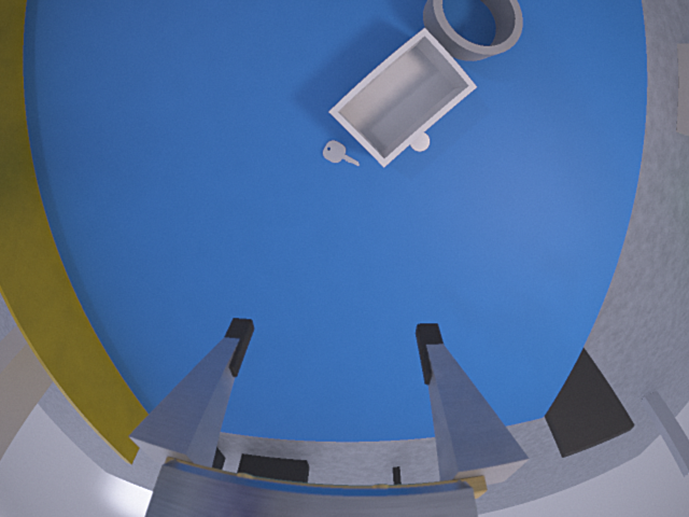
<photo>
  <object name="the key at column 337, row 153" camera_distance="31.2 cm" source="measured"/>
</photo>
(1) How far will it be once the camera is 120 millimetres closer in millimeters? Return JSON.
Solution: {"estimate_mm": 192}
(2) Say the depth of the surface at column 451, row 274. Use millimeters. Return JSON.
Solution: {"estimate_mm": 377}
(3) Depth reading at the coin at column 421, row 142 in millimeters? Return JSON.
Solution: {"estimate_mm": 303}
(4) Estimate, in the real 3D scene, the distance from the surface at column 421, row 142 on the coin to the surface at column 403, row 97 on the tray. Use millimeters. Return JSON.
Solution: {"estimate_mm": 53}
